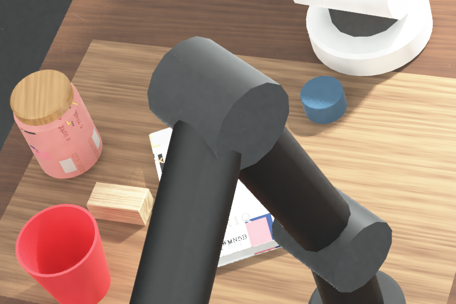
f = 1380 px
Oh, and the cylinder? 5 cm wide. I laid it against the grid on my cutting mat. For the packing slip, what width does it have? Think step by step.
Actual size = 5.0 cm (given)
So the width is 5.0 cm.
